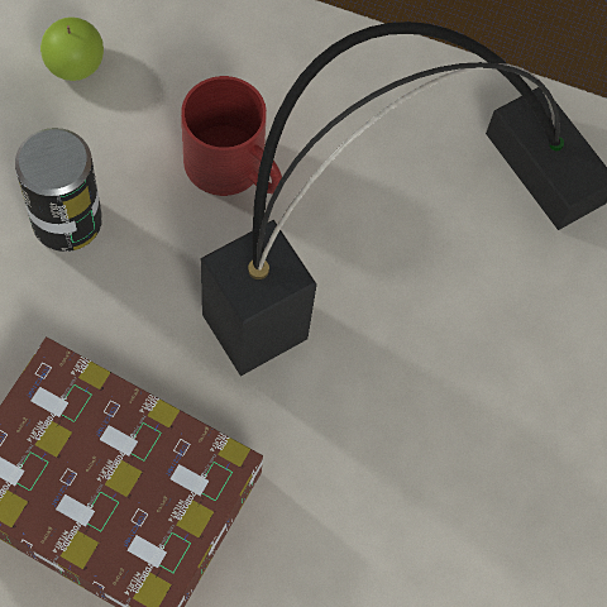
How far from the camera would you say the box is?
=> 113.4 centimetres
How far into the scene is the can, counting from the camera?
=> 116.4 centimetres
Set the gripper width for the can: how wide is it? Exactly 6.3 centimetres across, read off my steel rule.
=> 6.3 centimetres
